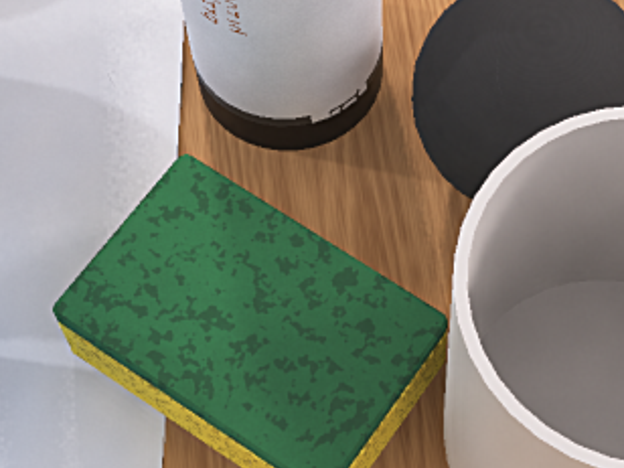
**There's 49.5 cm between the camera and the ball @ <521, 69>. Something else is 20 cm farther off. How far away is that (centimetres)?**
69.5

